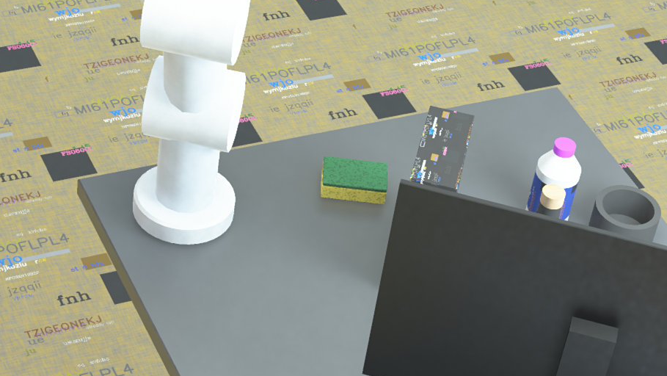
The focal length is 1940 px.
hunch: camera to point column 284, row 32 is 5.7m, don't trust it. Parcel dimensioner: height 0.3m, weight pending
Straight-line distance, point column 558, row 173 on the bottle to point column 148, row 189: 0.6m.
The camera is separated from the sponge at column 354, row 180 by 2.8m.
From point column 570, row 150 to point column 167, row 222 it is 0.6m.
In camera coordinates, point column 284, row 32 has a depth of 4.6m.
